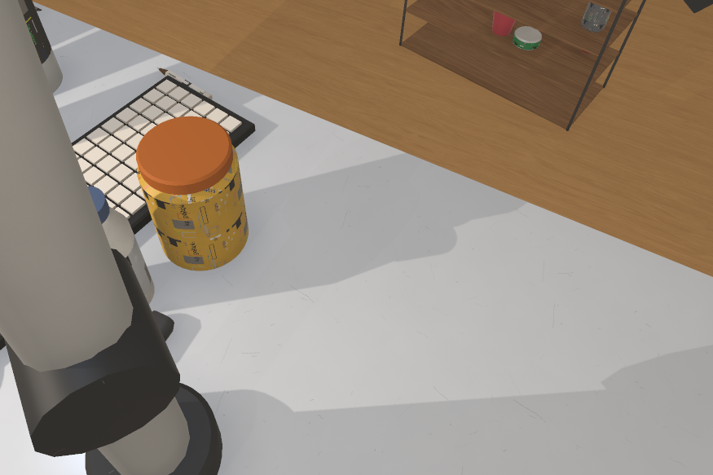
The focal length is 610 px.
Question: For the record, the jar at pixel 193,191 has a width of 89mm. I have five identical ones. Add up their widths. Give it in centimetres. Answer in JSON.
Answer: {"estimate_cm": 44.5}

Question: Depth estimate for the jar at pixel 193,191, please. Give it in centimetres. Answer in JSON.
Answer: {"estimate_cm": 53.9}

